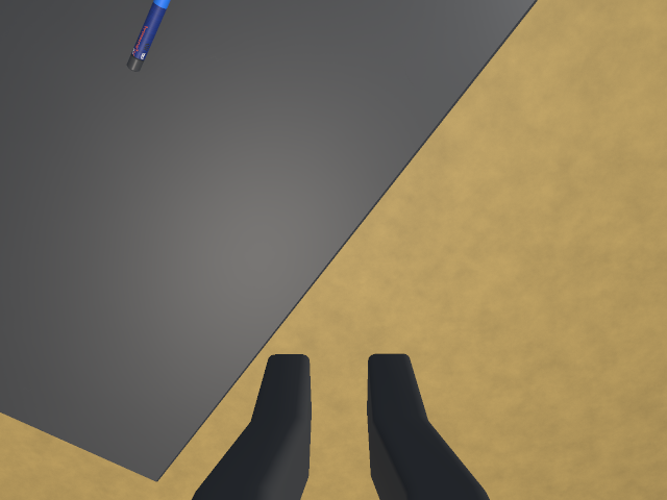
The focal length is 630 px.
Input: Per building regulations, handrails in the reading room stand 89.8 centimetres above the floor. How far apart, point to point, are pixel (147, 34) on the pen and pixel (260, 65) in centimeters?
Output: 6.7 centimetres.
